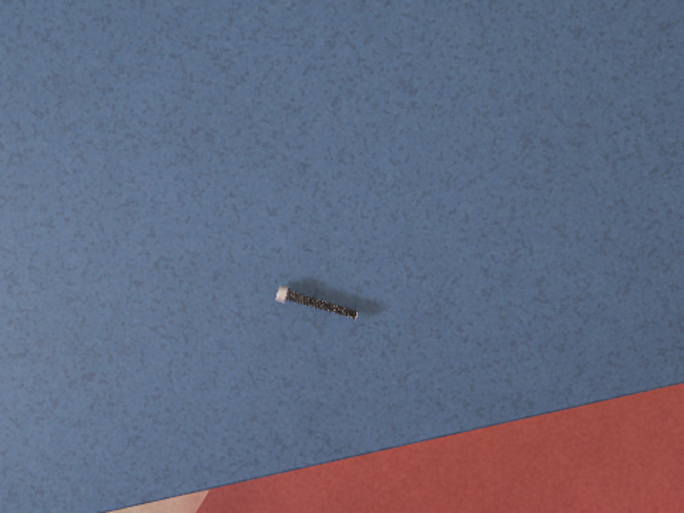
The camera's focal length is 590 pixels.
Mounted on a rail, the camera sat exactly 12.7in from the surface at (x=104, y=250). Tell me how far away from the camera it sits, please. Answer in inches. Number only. 12.7
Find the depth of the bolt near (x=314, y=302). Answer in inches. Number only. 12.2
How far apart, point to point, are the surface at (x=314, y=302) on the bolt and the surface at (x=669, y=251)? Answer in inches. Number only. 7.4
